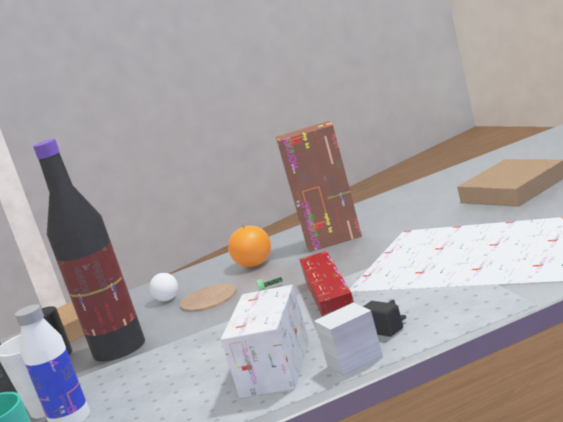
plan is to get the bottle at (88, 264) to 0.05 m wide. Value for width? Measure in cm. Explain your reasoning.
Distance from the camera ~ 124.1 cm
Opposite edges: (56, 258), (109, 239)
Size in the image = sqrt((109 - 56)**2 + (258 - 239)**2) = 56 px
Focal length ~ 940 px
Physical size = distance from the camera * size in the image / focal length = 124.1 * 56 / 940 = 7.4 cm
